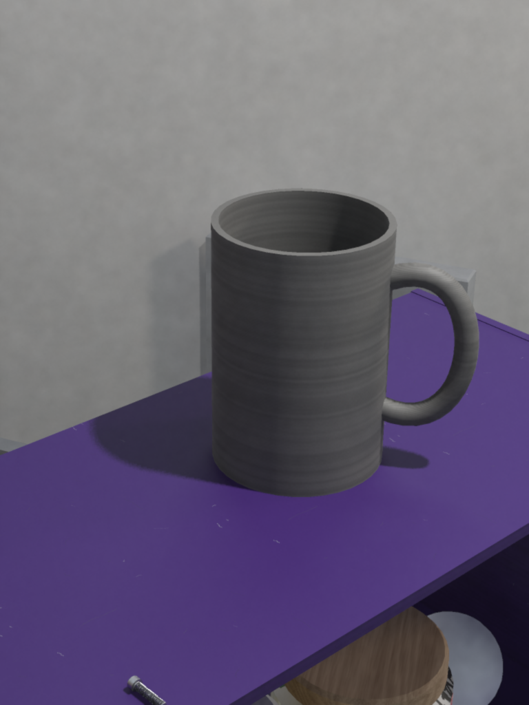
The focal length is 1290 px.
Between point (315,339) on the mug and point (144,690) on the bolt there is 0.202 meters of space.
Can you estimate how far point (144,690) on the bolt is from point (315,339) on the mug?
0.202 meters
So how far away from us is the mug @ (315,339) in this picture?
roughly 0.666 meters
